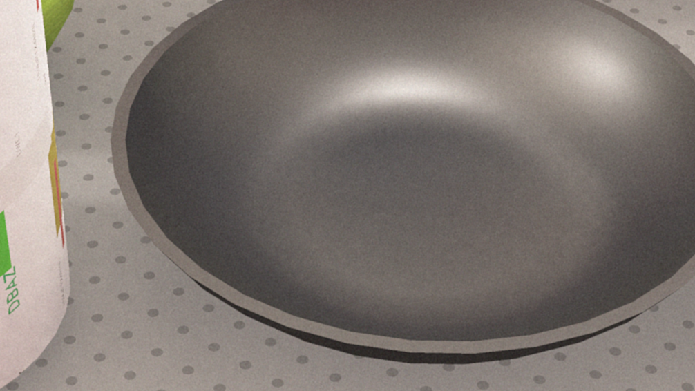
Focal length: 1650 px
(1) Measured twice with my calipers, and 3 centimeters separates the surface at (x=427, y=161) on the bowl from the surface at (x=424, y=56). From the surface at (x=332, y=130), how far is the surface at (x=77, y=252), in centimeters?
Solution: 6 centimeters.
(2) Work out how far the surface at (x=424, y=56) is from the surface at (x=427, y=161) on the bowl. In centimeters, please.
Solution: 3 centimeters.
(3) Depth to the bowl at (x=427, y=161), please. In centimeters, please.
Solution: 35 centimeters.
